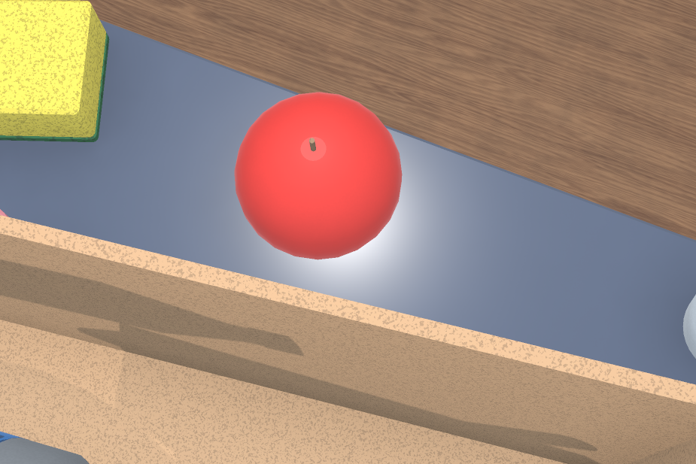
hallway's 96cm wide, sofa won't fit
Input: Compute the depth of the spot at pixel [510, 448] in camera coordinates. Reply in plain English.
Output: The spot at pixel [510, 448] is at a depth of 52.1cm.
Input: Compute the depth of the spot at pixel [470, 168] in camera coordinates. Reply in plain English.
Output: The depth of the spot at pixel [470, 168] is 56.8cm.
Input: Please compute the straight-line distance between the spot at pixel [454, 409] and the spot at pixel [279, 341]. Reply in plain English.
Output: Going straight from the spot at pixel [454, 409] to the spot at pixel [279, 341] covers 9cm.
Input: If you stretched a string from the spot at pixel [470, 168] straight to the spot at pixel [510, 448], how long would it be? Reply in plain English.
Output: Taking depth into account, the spot at pixel [470, 168] and the spot at pixel [510, 448] are 14.5cm apart.
